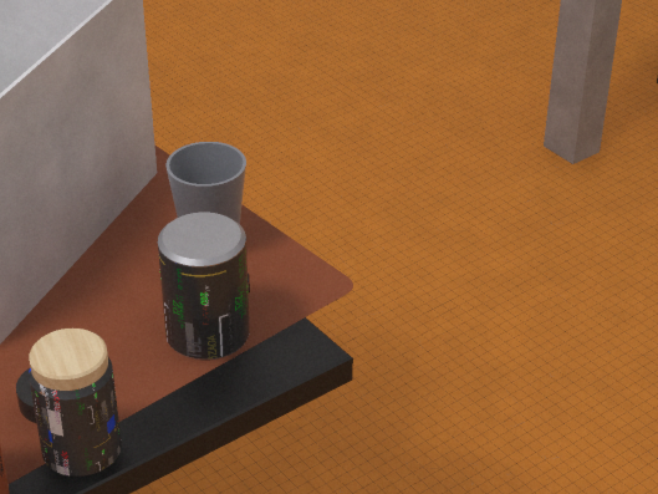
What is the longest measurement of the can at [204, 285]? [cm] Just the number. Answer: 12.5
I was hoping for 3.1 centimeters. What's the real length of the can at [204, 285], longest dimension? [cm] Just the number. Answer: 12.5
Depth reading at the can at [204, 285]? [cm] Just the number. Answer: 118.1
